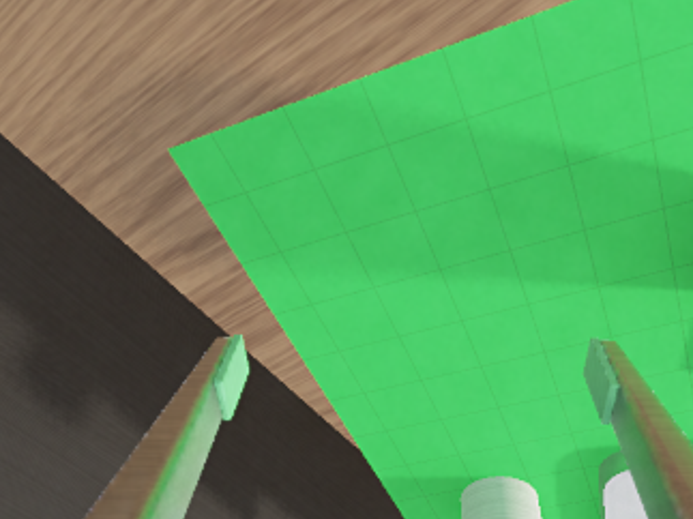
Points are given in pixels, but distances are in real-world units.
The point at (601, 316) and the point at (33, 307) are 48.5 centimeters apart.
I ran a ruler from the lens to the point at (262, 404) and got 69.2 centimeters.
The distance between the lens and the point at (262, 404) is 69.2 centimeters.
